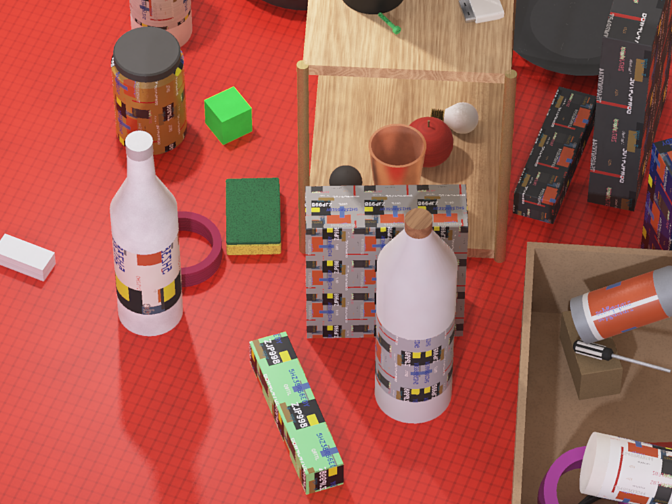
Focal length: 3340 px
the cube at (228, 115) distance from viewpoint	4.03 m
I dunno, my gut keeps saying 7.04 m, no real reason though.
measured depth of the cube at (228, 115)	4.03 m
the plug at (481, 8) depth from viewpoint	3.74 m
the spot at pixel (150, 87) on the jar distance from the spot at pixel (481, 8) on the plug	0.44 m
